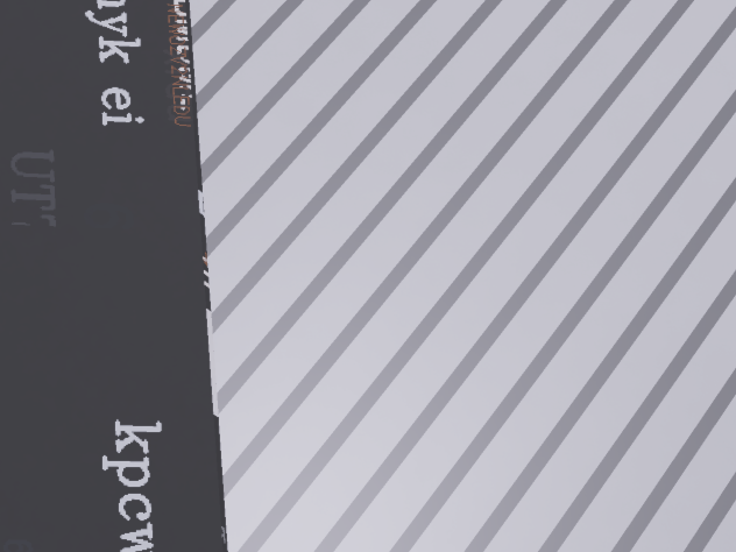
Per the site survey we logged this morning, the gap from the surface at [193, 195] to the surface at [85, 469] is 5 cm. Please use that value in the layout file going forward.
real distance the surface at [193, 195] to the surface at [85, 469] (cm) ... 5
